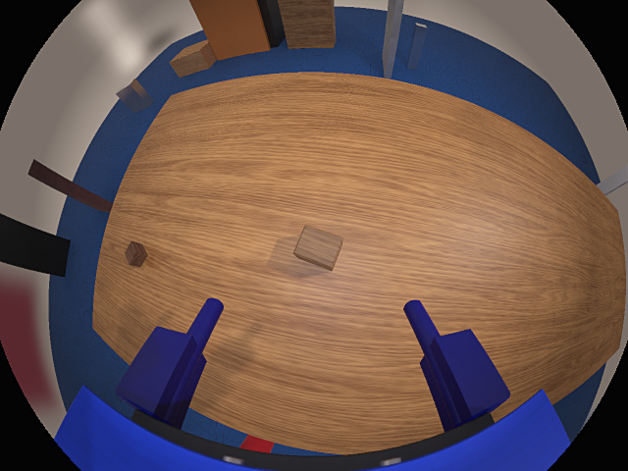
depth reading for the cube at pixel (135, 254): 22.4 cm
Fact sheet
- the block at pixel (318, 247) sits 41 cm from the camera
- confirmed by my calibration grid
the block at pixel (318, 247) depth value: 41 cm
